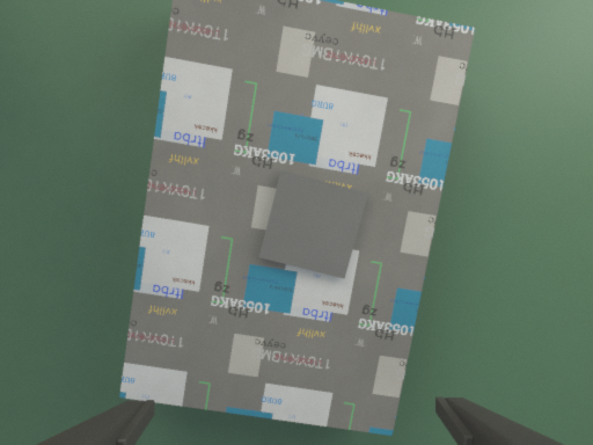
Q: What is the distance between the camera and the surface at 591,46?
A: Depth: 23.4cm.
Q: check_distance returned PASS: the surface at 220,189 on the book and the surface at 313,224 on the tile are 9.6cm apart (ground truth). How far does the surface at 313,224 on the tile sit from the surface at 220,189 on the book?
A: It comes to 9.6cm.
